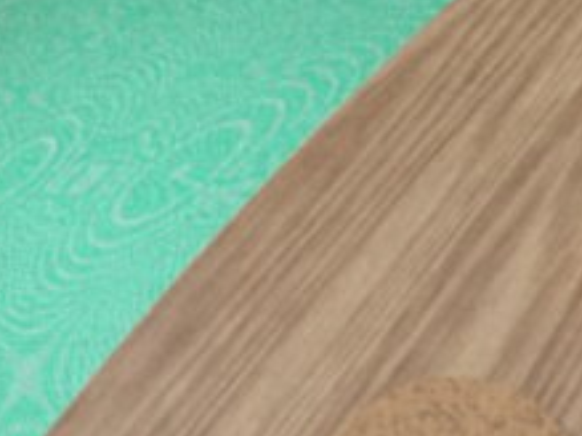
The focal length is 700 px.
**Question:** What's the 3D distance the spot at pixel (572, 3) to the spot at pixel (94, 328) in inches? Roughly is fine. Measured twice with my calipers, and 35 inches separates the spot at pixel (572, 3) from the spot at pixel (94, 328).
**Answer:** 35 inches

